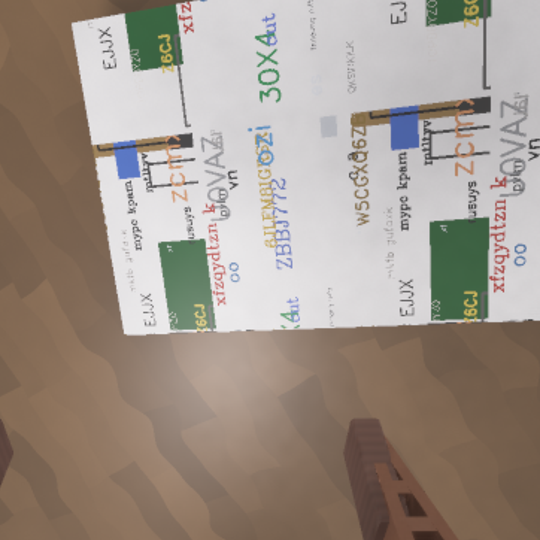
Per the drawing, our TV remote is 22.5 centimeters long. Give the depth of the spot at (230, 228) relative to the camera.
~21 centimeters.
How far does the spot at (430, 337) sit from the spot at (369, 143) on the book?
~10 centimeters.
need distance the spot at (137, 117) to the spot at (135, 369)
~13.3 centimeters.
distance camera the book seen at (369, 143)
~19.6 centimeters.
